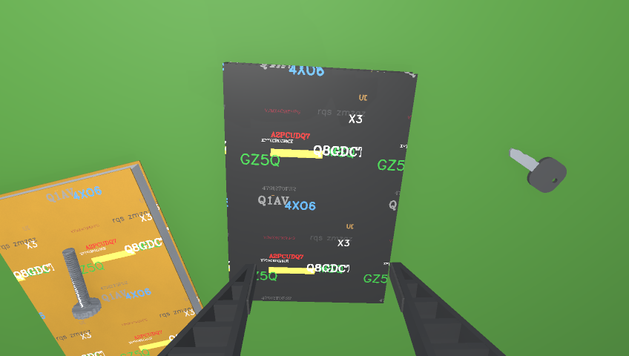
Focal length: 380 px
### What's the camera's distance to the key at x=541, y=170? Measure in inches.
11.4 inches

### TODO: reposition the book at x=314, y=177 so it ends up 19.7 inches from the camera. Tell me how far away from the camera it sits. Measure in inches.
10.8 inches

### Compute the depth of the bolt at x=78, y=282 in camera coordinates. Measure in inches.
11 inches

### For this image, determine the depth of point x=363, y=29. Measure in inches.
9.9 inches

